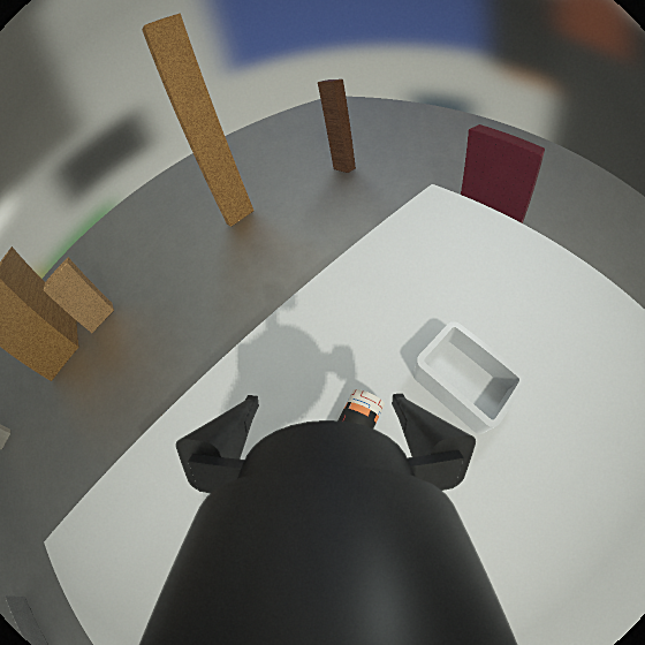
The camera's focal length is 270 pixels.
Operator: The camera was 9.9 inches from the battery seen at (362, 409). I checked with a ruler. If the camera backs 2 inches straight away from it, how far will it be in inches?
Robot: 11.9 inches
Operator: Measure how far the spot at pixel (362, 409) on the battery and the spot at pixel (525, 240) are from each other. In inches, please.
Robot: 17 inches
